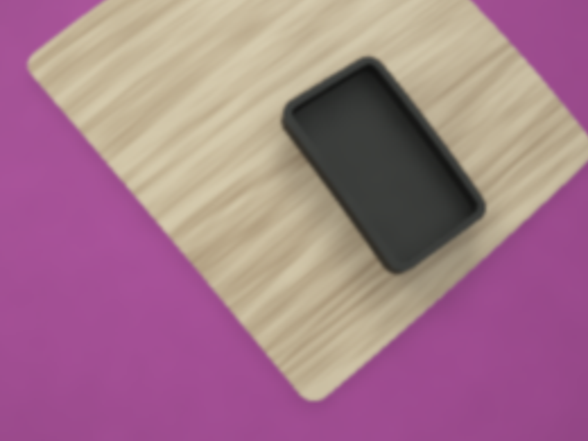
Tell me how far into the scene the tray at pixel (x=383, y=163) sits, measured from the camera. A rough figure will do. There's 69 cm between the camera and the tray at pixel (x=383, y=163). 69 cm
